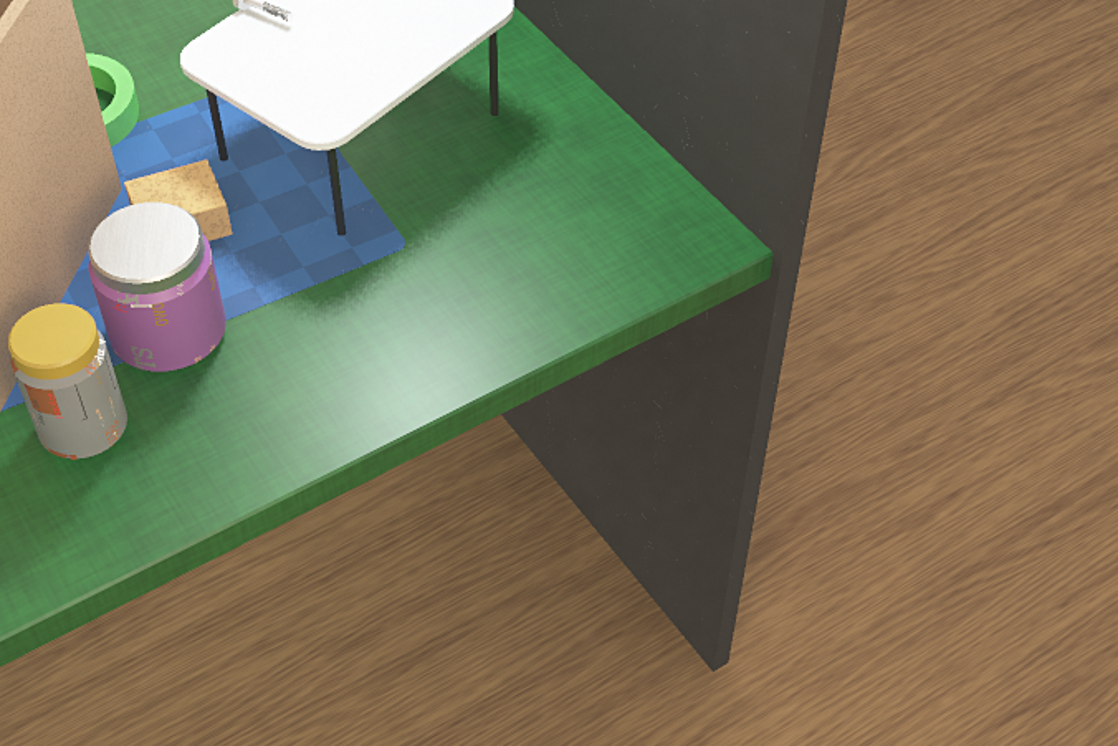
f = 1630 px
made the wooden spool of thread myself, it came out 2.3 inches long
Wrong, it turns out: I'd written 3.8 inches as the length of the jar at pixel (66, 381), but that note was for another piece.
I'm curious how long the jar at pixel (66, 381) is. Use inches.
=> 4.3 inches
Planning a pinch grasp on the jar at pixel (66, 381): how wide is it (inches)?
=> 2.3 inches
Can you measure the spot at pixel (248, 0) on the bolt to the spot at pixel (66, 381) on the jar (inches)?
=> 14.3 inches
